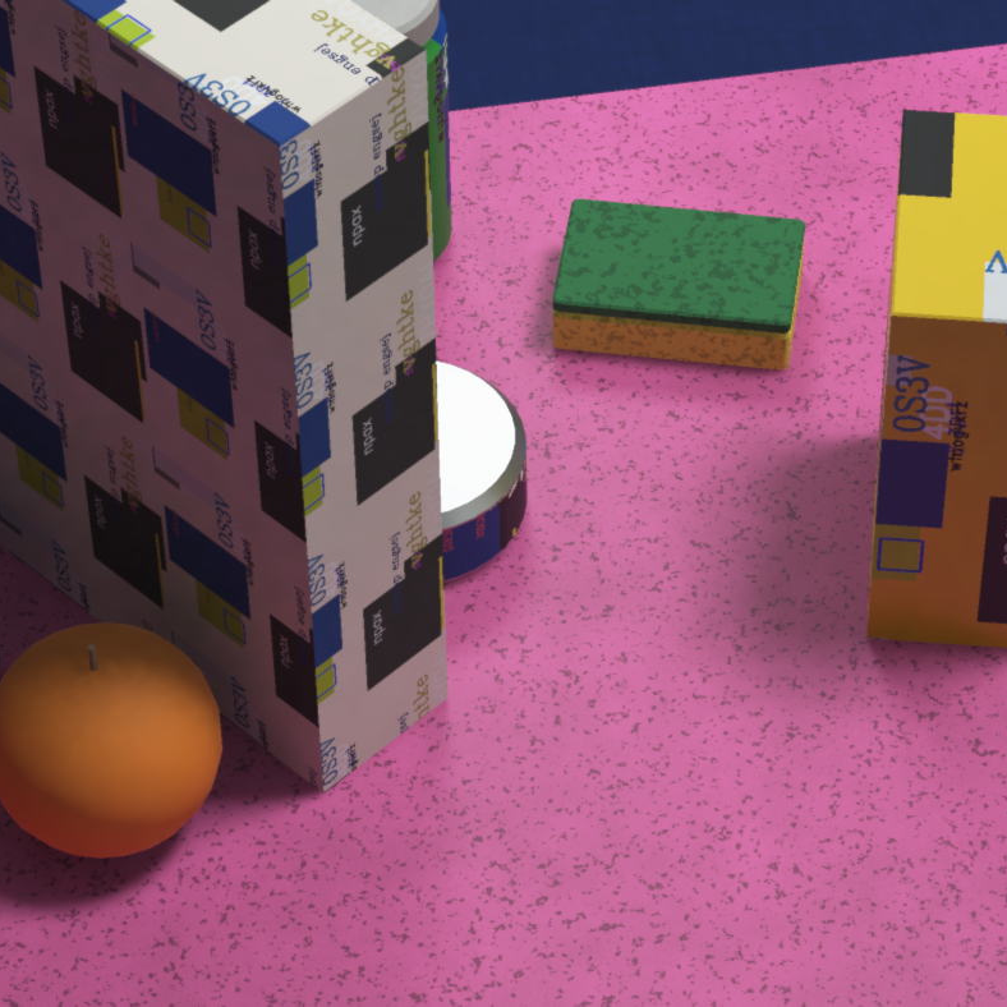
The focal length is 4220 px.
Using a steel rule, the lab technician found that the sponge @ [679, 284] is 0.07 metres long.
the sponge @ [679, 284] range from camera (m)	1.22
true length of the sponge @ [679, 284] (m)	0.07
